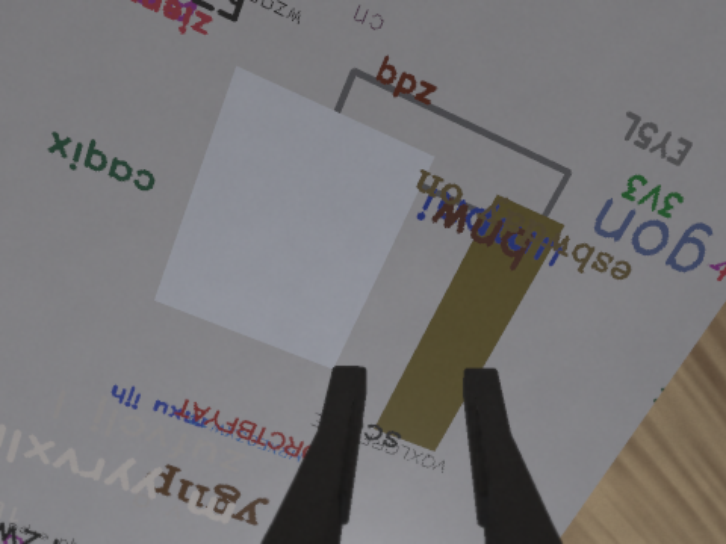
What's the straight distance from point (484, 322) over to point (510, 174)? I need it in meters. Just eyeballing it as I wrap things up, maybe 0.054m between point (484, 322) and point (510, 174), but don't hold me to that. Somewhere around 0.043m.
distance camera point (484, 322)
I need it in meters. 0.186m or so.
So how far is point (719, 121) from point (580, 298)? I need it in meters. roughly 0.057m
